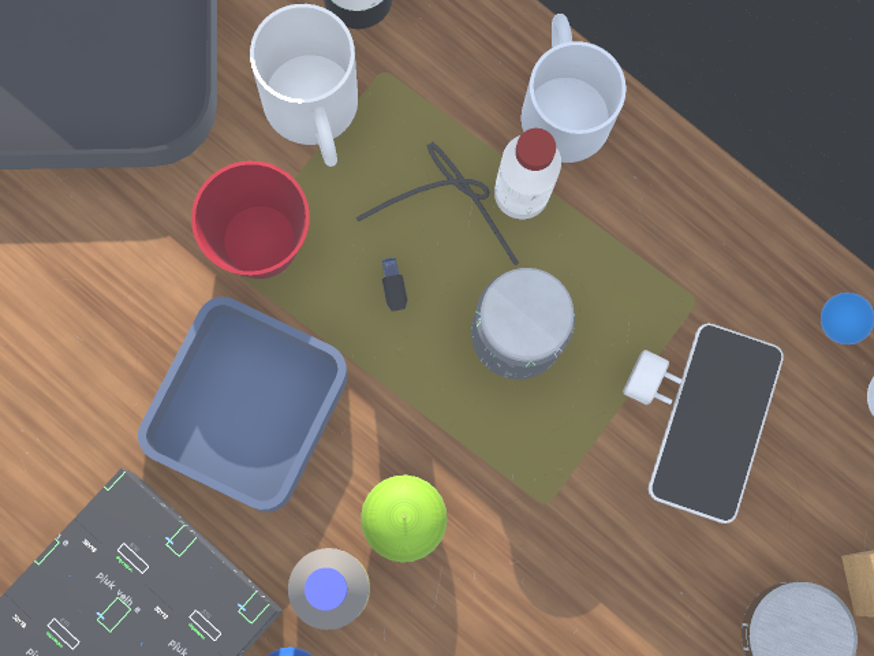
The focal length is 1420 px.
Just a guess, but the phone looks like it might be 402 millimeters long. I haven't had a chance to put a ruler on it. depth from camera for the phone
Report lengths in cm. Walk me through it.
Physical size ≈ 15.3 cm
Opposite edges: (689, 511), (743, 335)
Size in pixels = √((743 - 689)² + (511 - 335)²) = 184 px
Depth = focal length · physical size / size in pixels = 1420 · 15.3 / 184 = 118.1 cm
